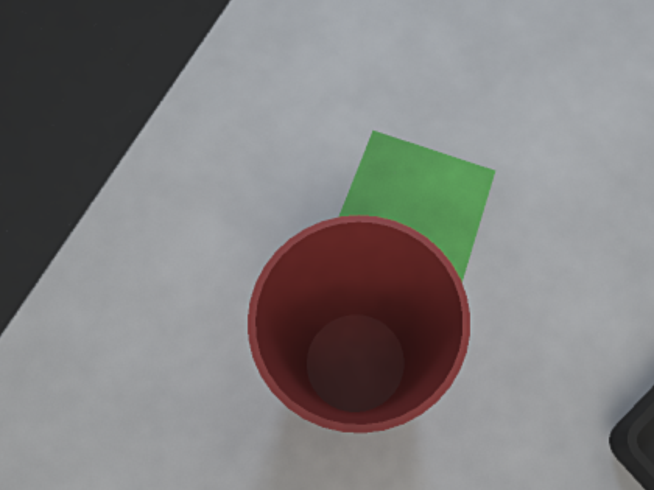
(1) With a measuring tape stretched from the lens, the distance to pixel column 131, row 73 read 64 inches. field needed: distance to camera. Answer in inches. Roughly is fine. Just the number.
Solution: 64
